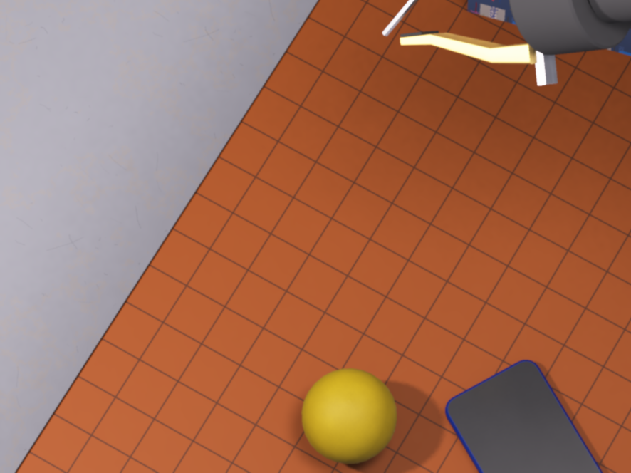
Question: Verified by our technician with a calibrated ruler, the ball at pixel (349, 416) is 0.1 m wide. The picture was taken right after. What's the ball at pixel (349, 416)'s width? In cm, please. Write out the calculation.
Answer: True size ≈ 10.0 cm (given)
There's nothing to calculate: the width is 10.0 cm.
